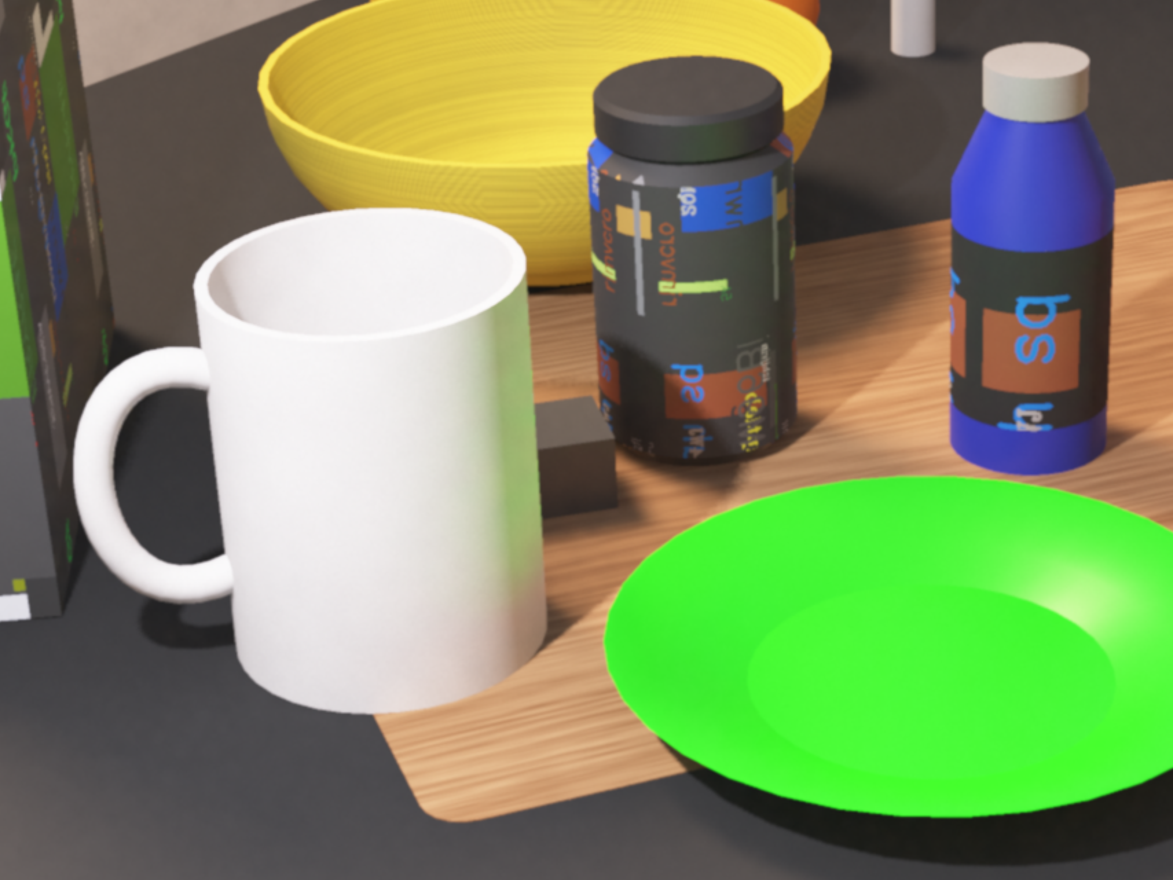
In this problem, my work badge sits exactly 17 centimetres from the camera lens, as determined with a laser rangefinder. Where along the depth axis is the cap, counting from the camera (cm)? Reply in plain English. The depth at the cap is 117.8 centimetres.
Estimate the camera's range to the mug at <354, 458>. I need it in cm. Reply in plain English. The mug at <354, 458> has a depth from the camera of 71.1 centimetres.
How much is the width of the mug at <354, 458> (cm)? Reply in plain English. The span of the mug at <354, 458> from edge to edge is 11.9 centimetres.
